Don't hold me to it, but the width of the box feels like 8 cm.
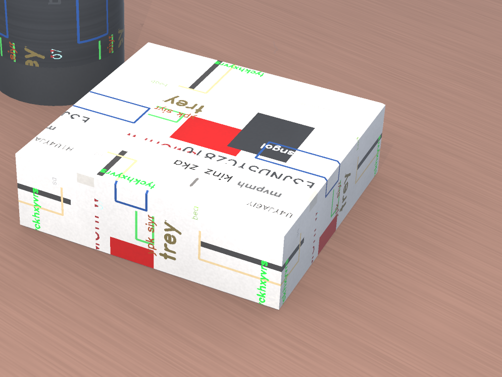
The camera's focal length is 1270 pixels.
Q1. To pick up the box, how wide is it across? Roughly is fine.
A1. 9 cm

